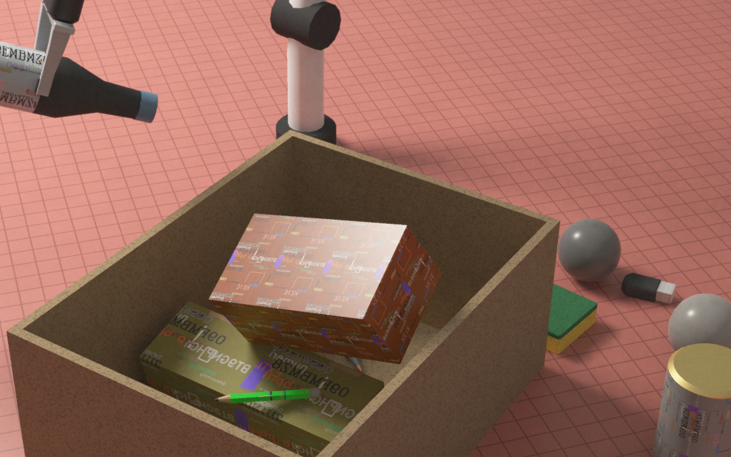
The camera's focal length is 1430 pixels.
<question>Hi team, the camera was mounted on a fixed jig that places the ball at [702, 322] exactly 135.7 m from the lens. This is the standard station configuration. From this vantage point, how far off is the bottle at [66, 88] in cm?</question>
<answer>about 135.3 cm</answer>
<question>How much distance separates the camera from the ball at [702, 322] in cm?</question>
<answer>Roughly 135.7 cm. The 135.7 m figure must have the wrong number or unit.</answer>
